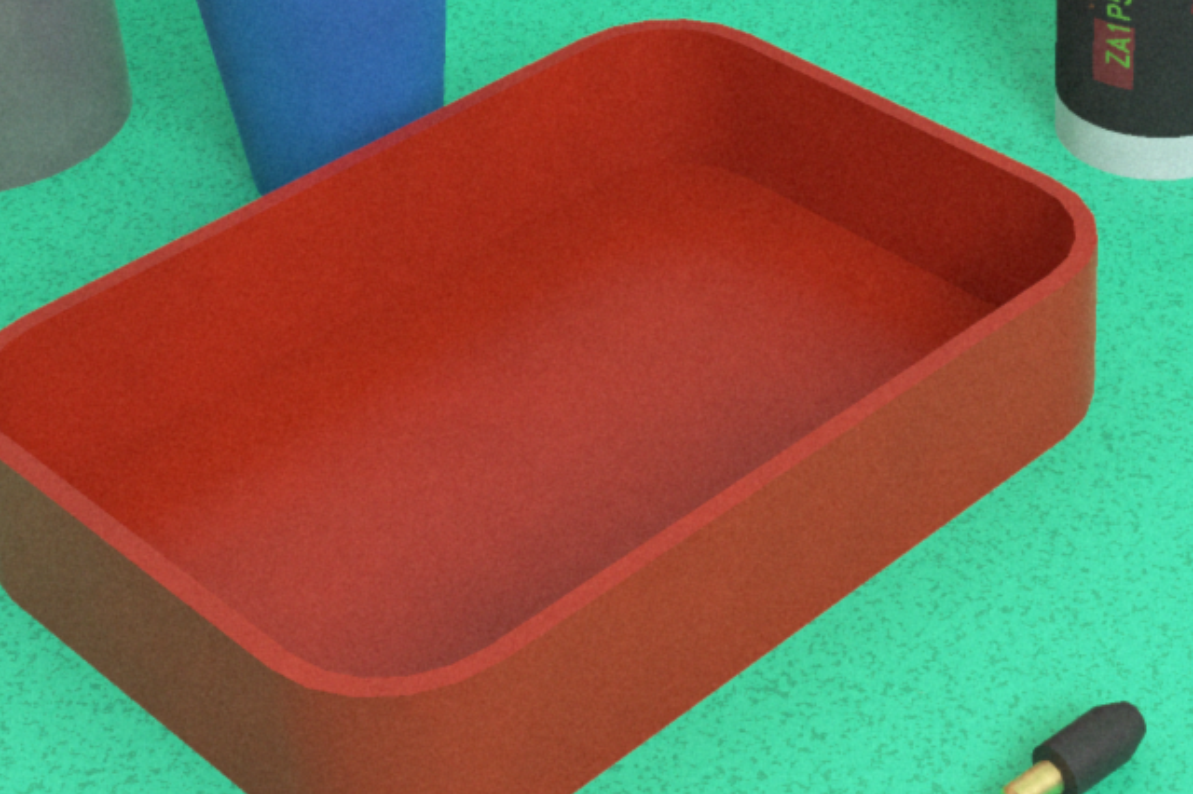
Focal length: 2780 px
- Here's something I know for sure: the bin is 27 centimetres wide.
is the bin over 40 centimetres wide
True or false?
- False.
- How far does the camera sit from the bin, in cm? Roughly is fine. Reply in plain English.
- That's 73 centimetres.
